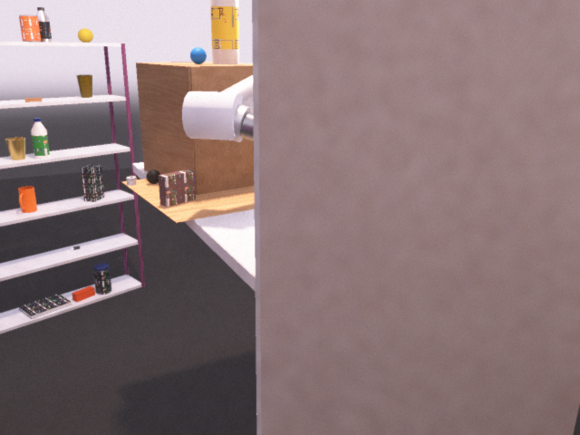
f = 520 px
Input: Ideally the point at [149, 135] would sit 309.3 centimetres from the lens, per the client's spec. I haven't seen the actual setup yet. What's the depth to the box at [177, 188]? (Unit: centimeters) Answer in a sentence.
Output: I'd estimate 126.3 centimetres.
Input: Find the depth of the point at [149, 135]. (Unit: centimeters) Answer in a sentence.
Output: It's about 153.2 centimetres away.
